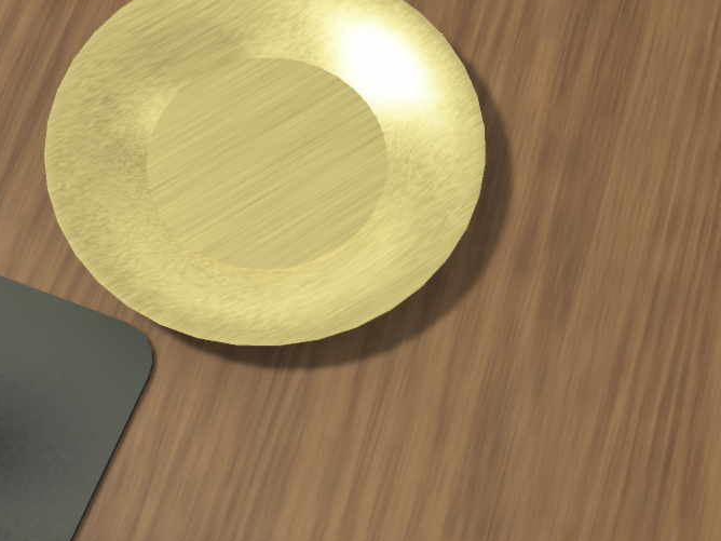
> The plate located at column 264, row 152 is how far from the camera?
Roughly 570 millimetres.
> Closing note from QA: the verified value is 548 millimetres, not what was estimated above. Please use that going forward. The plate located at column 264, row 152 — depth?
The camera is 548 millimetres from the plate located at column 264, row 152.
